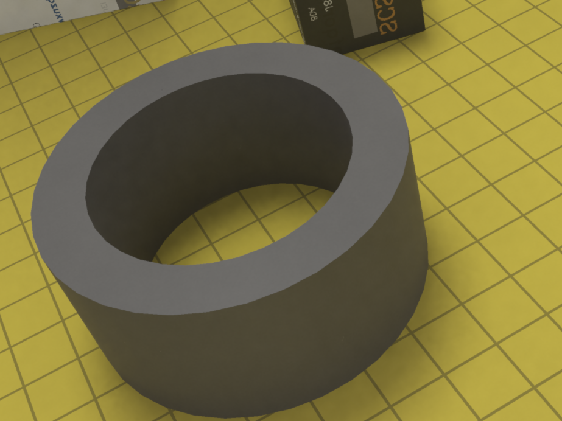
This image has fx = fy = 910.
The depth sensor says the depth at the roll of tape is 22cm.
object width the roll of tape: 10cm
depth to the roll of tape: 22cm
